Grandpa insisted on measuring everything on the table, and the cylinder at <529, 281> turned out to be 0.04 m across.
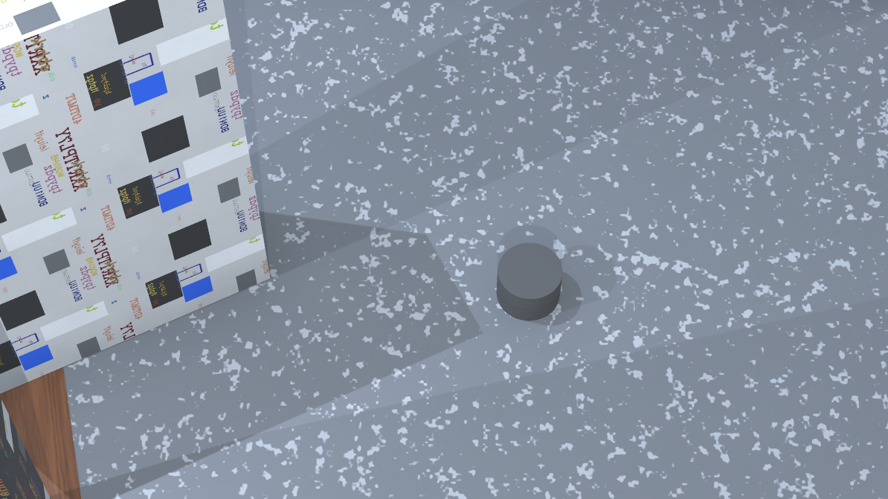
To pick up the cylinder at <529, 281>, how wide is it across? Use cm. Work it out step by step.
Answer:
Physical size ~ 4.0 cm, as given
So the width is 4.0 cm.
